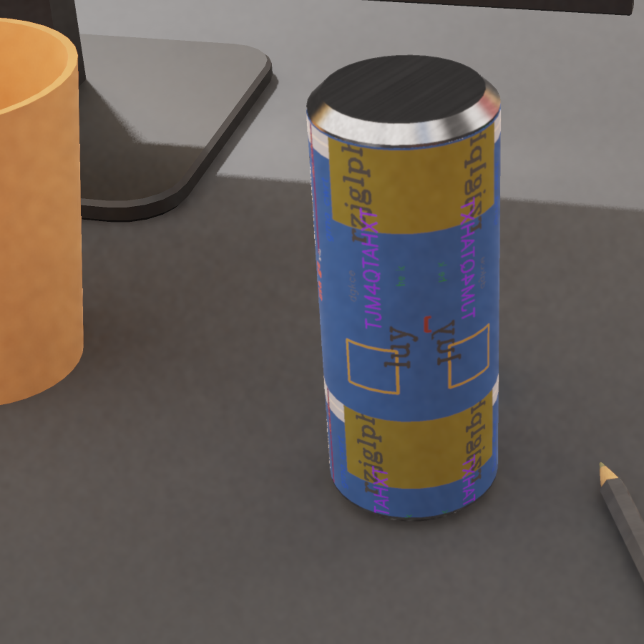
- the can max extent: 14 centimeters
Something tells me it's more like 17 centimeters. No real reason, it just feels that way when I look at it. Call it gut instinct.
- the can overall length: 14 centimeters
